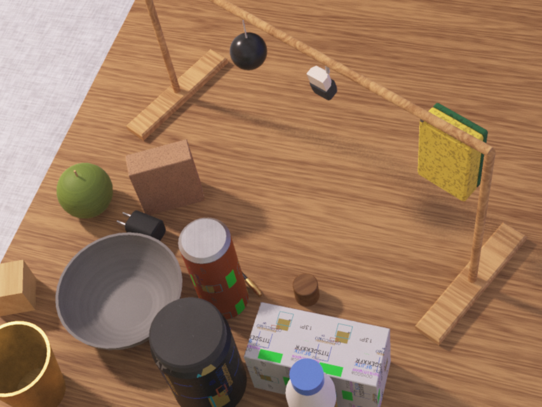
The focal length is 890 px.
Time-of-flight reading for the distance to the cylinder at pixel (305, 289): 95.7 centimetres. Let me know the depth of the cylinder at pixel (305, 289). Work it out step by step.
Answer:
Distance from the camera ≈ 95.7 cm (your figure)
No estimate is needed, so the answer is 95.7 cm.
